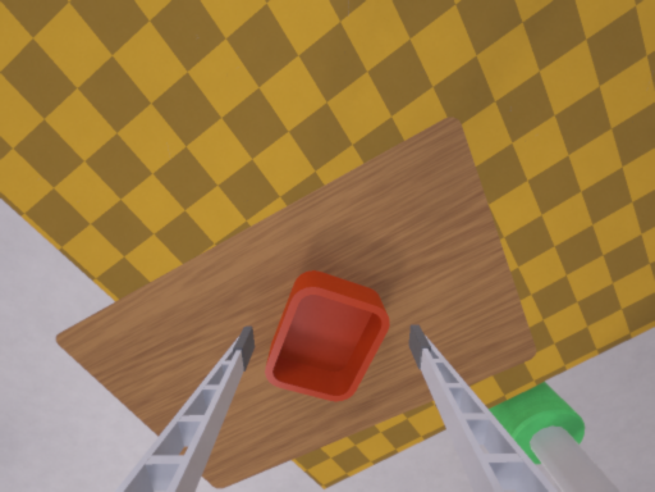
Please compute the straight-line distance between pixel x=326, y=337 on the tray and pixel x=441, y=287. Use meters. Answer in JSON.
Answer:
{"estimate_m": 0.127}
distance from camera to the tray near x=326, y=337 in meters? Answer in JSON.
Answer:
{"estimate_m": 0.274}
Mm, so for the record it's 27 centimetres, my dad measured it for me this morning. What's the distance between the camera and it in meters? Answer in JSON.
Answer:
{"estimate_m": 0.27}
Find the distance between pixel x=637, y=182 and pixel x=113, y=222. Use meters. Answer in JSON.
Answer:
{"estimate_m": 0.46}
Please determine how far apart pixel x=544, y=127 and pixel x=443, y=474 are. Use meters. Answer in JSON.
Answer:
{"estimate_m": 1.754}
